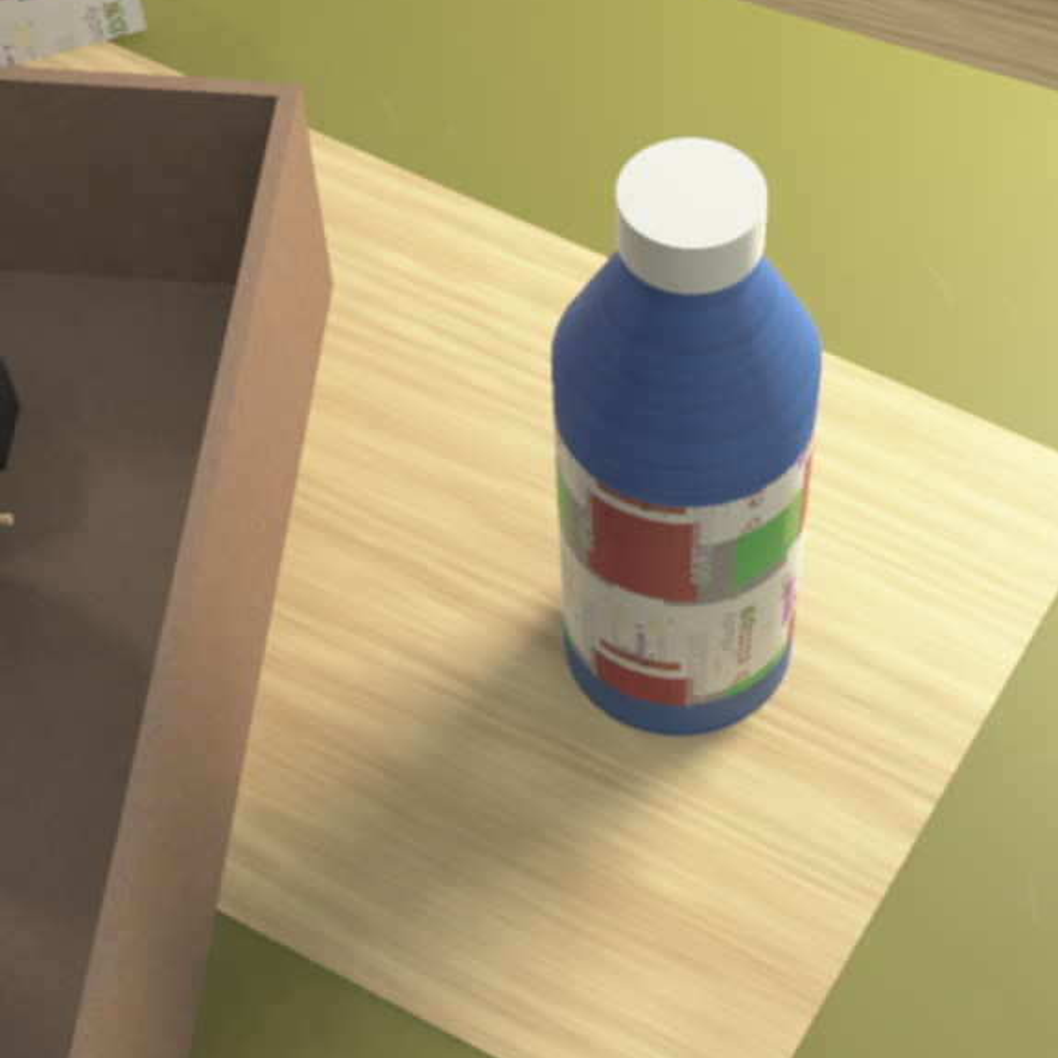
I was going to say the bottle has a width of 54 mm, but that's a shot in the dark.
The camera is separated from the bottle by 473 mm.
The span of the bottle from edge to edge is 57 mm.
